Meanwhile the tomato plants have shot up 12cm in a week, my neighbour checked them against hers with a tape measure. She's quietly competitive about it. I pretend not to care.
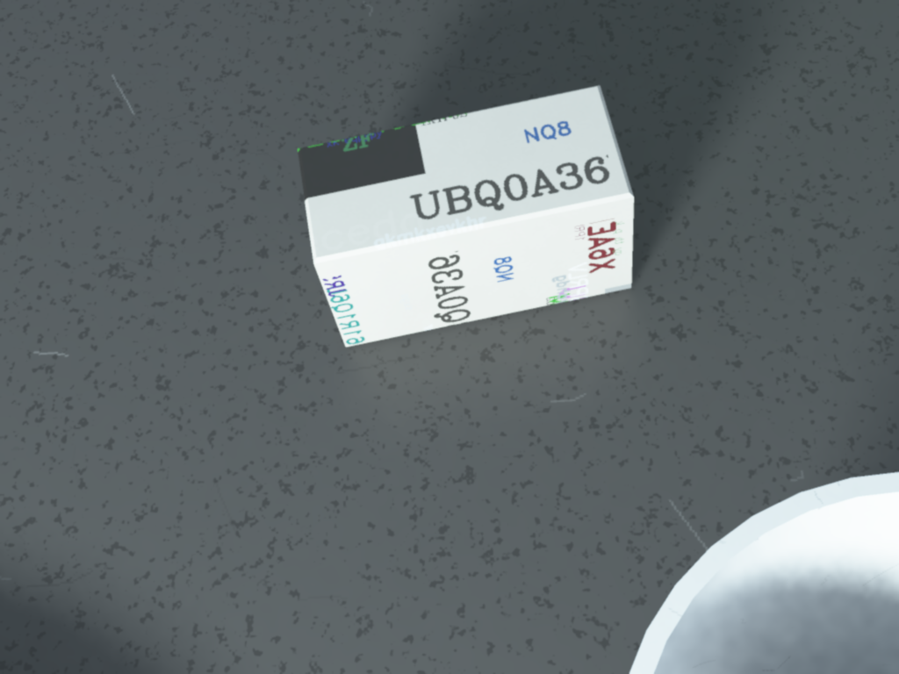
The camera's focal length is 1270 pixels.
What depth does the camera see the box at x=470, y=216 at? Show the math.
True size ~ 7.0 cm
Endpoints: (312, 250), (629, 183)
Size in pixels = sqrt((629 - 312)**2 + (250 - 183)**2) = 324 px
Depth = focal length * true size / size in pixels = 1270 * 7.0 / 324 = 27.4 cm
